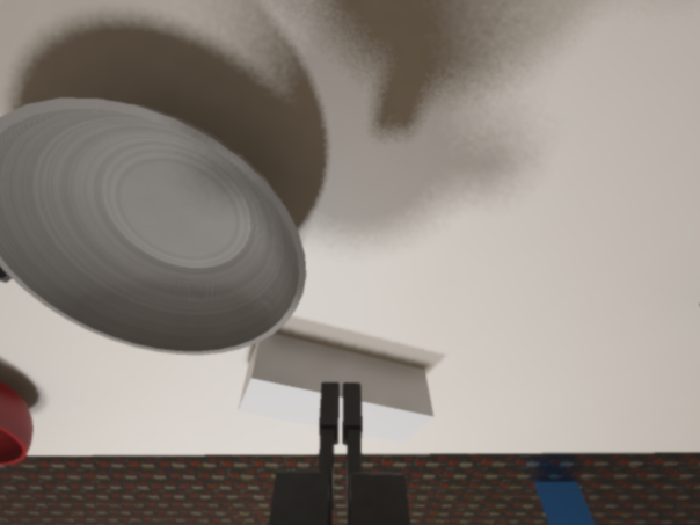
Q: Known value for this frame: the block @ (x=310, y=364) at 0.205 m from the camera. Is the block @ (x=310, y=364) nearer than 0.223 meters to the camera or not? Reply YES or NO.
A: YES.
